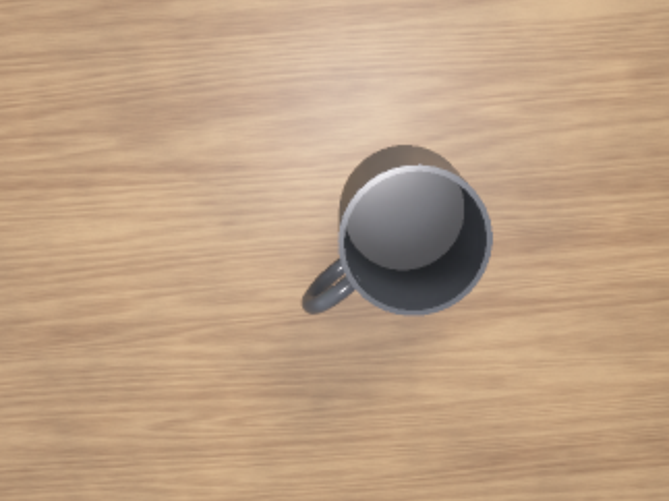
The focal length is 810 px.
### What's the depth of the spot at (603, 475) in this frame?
54.3 cm

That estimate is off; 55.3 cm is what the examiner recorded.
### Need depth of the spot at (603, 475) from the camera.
55.3 cm

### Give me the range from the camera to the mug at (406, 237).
51 cm

